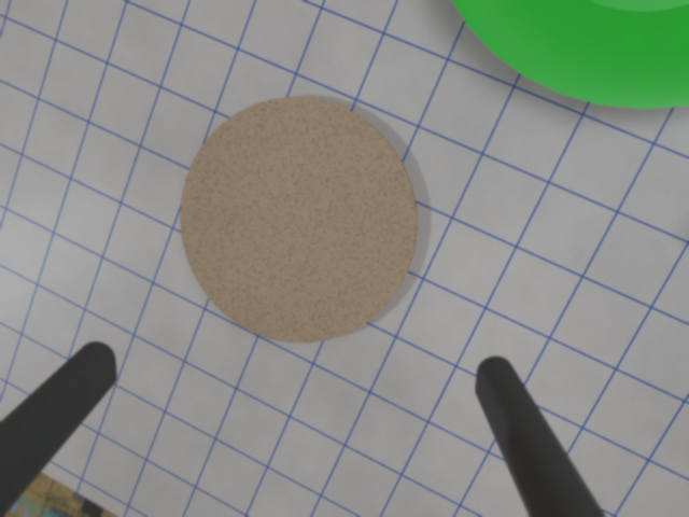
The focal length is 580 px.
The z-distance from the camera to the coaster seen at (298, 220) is 232 millimeters.
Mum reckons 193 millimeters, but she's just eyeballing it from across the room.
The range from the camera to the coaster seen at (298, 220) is 232 millimeters.
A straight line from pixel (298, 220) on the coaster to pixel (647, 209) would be 130 millimeters long.
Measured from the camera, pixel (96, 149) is 252 millimeters away.
